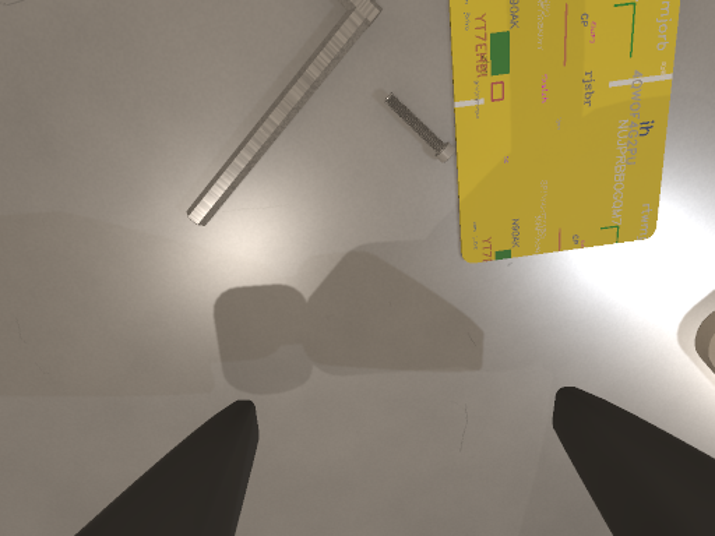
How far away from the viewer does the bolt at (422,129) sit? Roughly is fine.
About 4 inches.
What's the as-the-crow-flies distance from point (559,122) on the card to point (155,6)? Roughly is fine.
About 4 inches.
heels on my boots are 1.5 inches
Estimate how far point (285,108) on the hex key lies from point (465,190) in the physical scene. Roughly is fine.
About 2 inches.
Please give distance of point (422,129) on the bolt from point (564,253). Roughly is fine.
About 2 inches.
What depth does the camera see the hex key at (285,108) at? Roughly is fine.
About 4 inches.
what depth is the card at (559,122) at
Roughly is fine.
About 4 inches.
